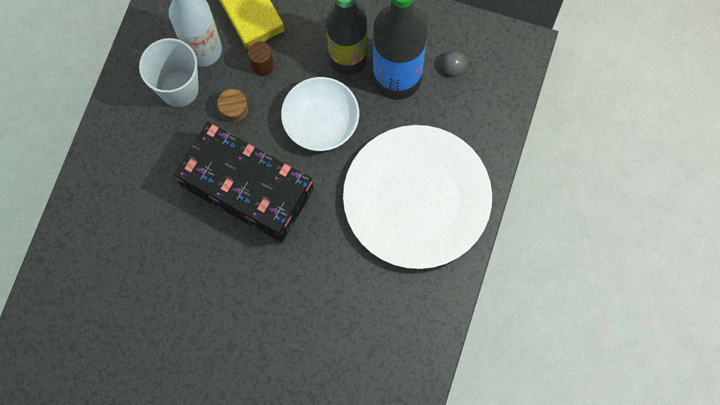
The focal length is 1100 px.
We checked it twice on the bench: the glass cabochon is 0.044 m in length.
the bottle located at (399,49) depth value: 1.5 m
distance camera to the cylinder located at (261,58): 1.7 m
